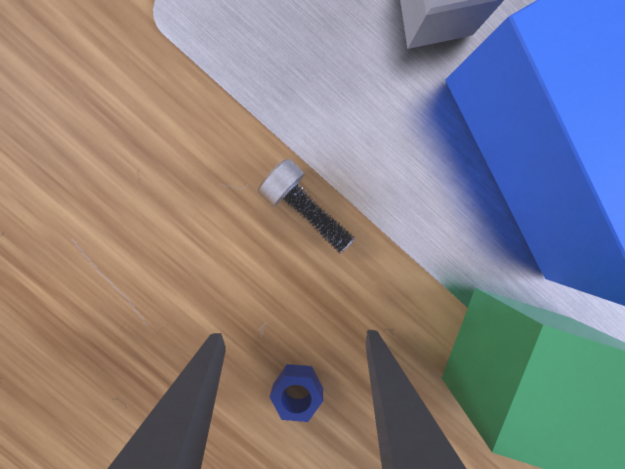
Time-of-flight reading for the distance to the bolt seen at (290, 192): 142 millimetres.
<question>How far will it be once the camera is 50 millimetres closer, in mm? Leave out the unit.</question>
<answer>92</answer>
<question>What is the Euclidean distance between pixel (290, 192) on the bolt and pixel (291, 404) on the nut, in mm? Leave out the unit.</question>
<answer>104</answer>
